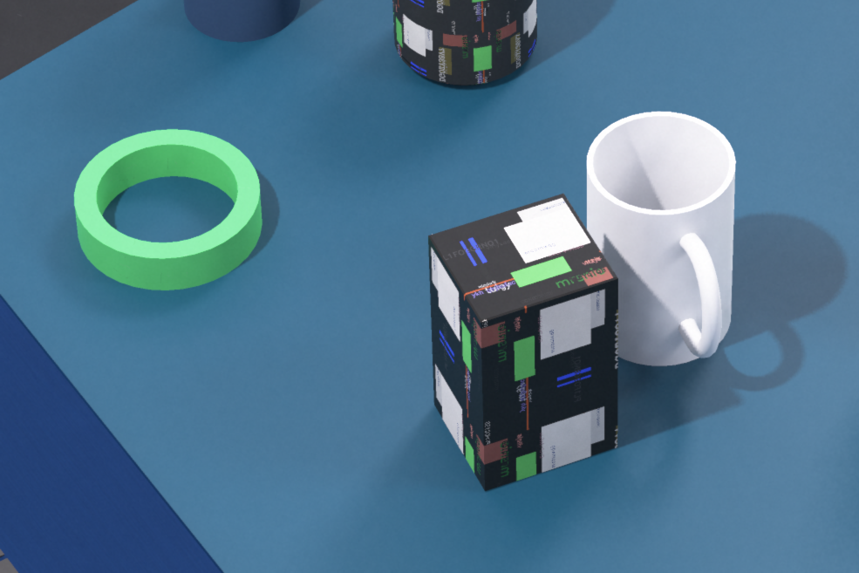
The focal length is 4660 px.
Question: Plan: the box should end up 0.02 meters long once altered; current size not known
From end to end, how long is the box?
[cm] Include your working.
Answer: Depth: about 236.4 cm
Endpoints: (521, 206), (530, 476)
Span in the image = sqrt((530 - 521)^2 + (476 - 206)^2) = 270 px
True span = depth * span in the image / focal length = 236.4 * 270 / 4660 = 13.7 cm
